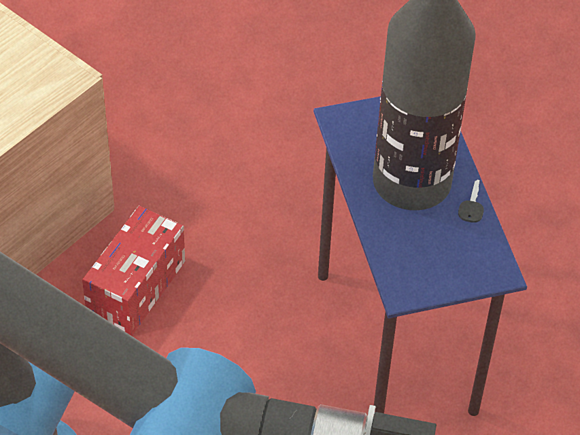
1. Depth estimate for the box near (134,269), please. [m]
2.04 m
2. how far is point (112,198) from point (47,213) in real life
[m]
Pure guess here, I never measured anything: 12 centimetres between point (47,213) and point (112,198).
0.13 m
